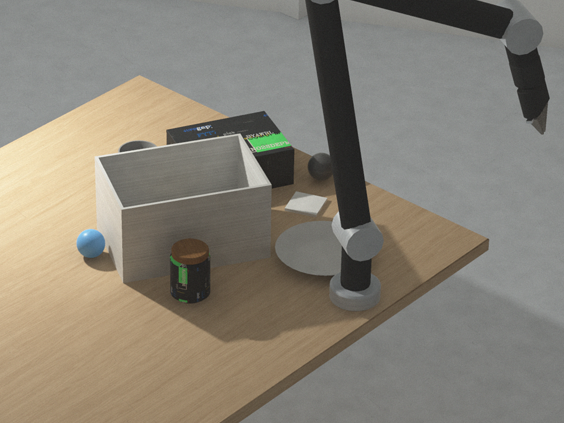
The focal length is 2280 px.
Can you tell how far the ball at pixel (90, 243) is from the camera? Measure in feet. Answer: 14.6 feet
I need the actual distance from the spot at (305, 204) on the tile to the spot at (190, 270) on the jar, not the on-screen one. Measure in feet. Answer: 1.4 feet
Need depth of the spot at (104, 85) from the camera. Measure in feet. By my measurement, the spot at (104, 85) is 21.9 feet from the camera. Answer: 21.9 feet
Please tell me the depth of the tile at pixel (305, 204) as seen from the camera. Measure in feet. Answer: 15.3 feet
